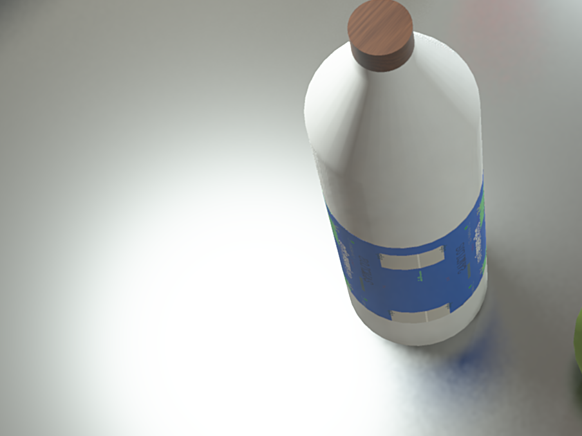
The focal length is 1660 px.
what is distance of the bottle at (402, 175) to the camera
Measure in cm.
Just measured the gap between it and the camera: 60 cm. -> 60
